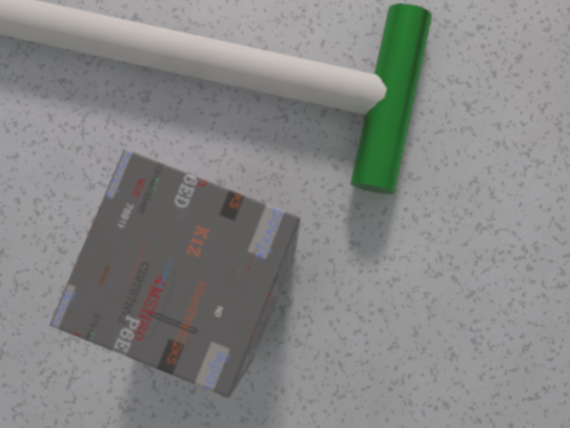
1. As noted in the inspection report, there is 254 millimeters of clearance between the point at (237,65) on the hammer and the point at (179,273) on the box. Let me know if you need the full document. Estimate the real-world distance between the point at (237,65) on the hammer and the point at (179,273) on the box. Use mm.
254 millimeters
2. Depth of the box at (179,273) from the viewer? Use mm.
~368 millimeters
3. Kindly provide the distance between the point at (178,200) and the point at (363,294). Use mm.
~258 millimeters
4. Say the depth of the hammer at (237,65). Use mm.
~587 millimeters
